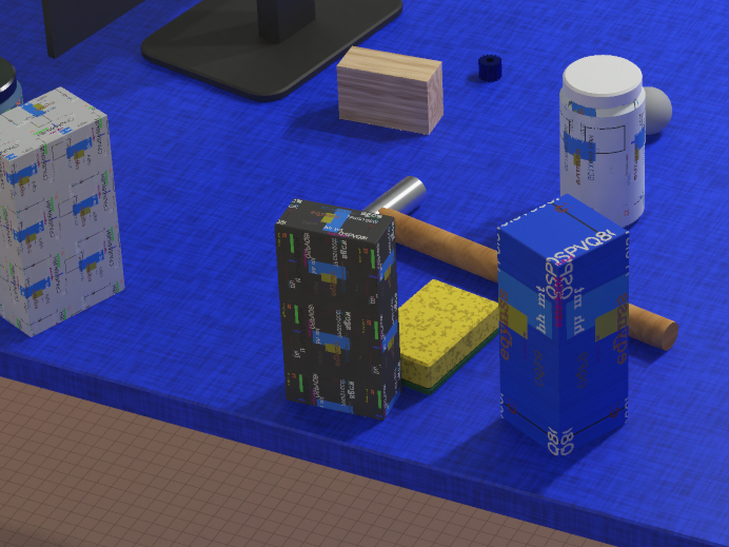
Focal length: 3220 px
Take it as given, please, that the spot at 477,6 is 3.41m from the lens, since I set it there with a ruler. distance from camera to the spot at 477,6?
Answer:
3.41m
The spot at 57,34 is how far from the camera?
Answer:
3.08m
